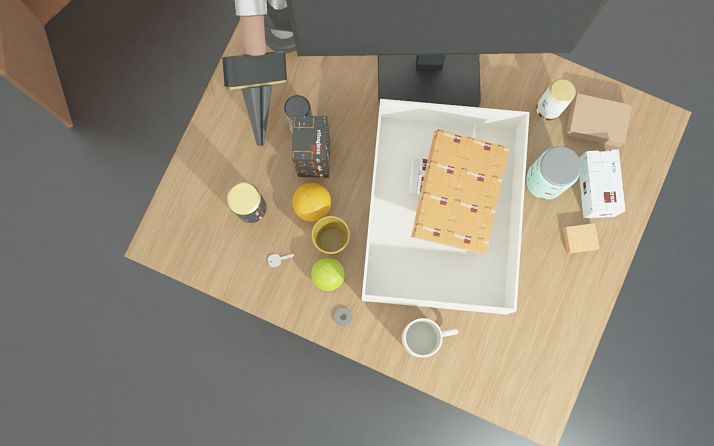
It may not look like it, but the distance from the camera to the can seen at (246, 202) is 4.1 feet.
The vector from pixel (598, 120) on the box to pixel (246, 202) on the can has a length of 1.8 feet.
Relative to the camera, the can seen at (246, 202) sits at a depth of 4.1 feet.
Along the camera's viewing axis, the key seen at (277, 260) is 4.3 feet out.
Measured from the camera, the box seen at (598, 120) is 4.4 feet away.
